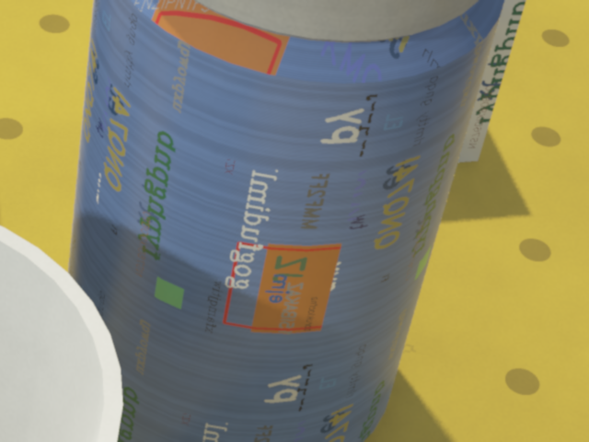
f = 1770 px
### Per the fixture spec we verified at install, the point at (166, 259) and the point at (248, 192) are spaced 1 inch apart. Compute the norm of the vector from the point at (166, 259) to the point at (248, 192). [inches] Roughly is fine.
1

